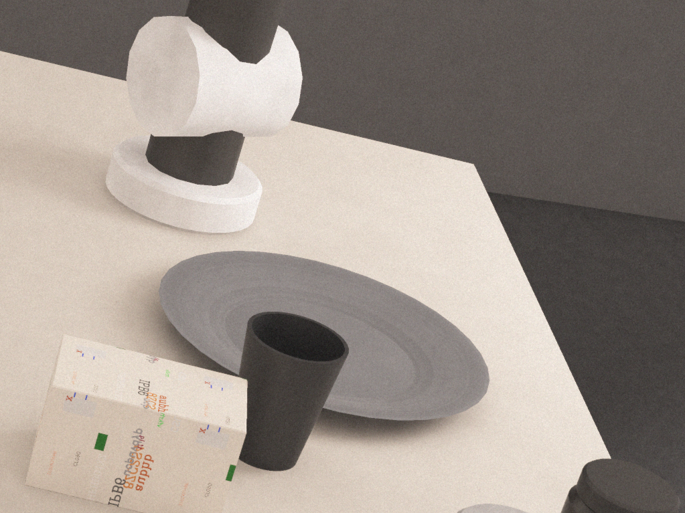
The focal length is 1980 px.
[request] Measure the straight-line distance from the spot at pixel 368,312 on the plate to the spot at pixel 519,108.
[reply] About 2848 millimetres, straight-line.
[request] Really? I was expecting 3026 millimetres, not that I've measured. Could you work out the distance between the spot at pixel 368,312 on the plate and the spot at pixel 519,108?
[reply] ~2848 millimetres
